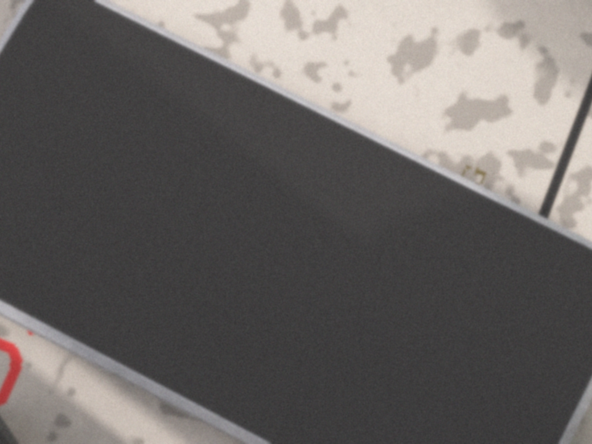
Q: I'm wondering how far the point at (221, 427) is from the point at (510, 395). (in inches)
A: 2.4 inches.
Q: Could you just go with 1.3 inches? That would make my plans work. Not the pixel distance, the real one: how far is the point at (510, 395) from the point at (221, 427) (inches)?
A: 2.4 inches.
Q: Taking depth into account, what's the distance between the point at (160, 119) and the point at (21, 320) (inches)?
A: 2.1 inches.
